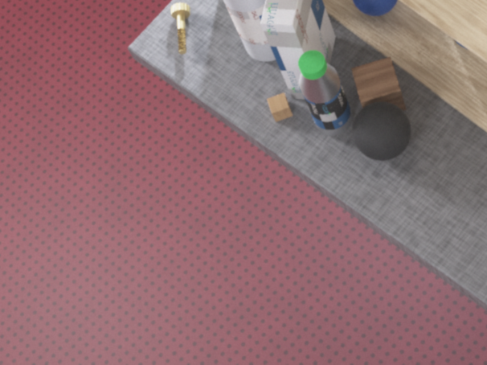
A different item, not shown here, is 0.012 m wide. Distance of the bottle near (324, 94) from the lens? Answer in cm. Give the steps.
Physical size ≈ 4.3 cm
Opposite edges: (305, 99), (341, 86)
Size in the image = sqrt((341 - 305)^2 + (99 - 86)^2) = 38 px
Focal length ≈ 1560 px
Distance = focal length * physical size / size in the image = 1560 * 4.3 / 38 = 176.5 cm
